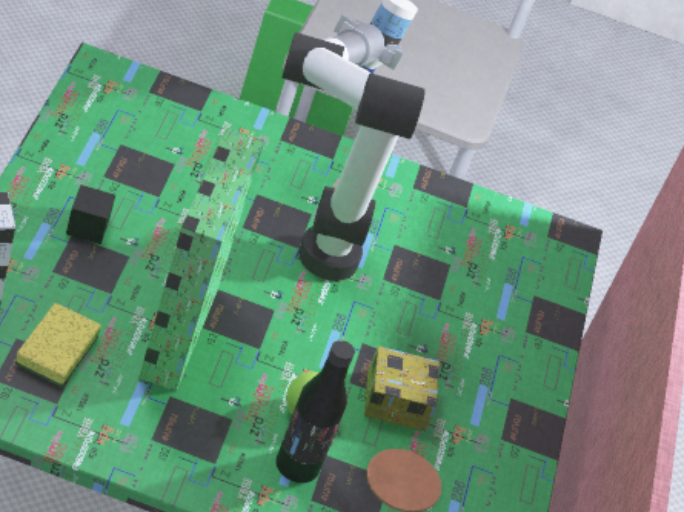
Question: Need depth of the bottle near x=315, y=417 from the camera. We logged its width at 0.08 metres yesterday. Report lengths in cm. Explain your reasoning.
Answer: Actual size = 8.0 cm, as given
Opposite edges: (296, 402), (341, 420)
Size in pixels = √((341 − 296)² + (420 − 402)²) = 48 px
Focal length ≈ 1820 px
Distance = focal length × actual size ÷ size in pixels = 1820 × 8.0 ÷ 48 = 303.3 cm
